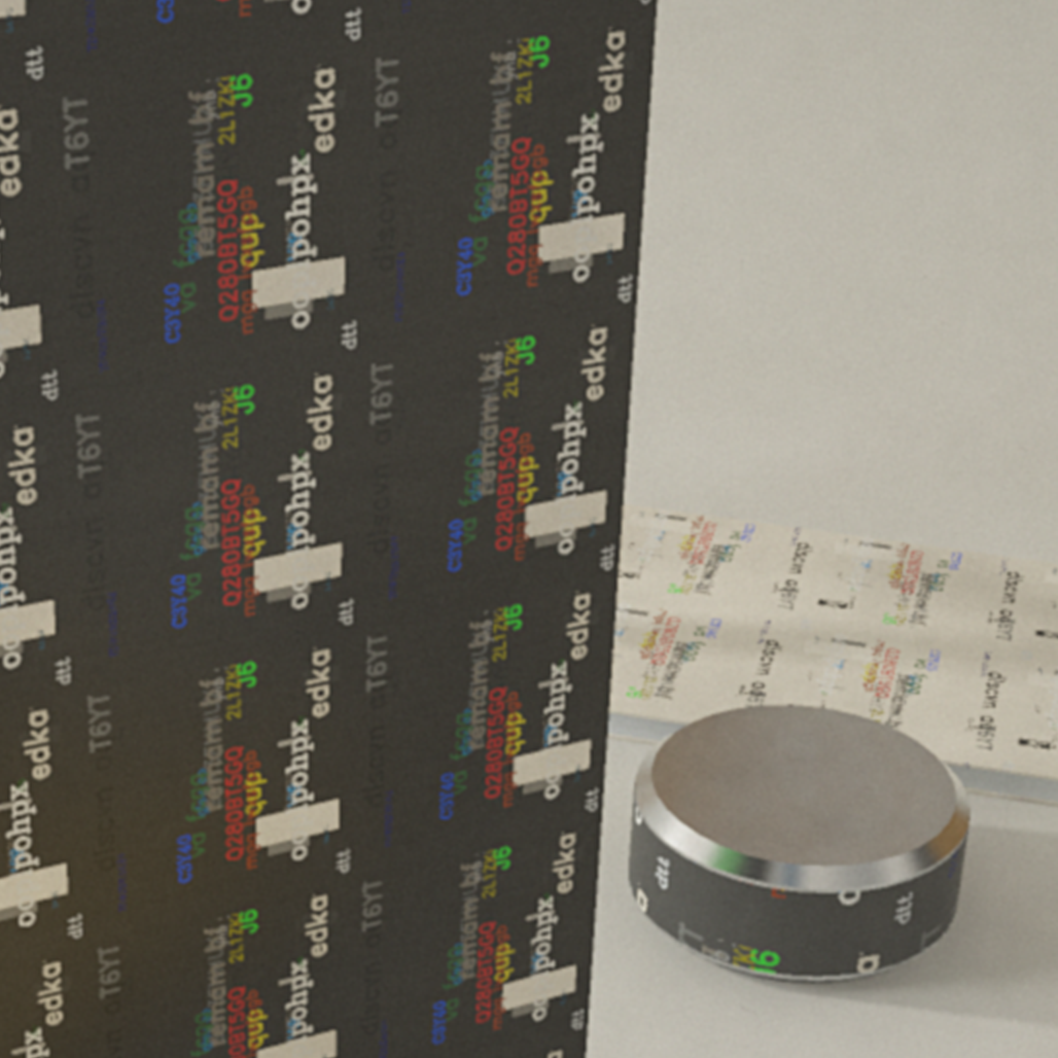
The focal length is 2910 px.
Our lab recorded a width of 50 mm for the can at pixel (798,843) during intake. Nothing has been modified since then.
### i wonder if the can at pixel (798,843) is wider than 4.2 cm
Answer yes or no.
Yes.

